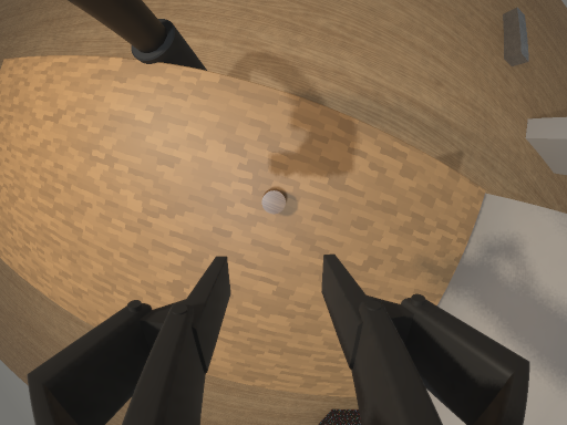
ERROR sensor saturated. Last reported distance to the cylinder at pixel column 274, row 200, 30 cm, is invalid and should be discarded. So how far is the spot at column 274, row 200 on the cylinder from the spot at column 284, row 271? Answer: 13.6 cm
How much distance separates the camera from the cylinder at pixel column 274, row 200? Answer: 36.6 cm
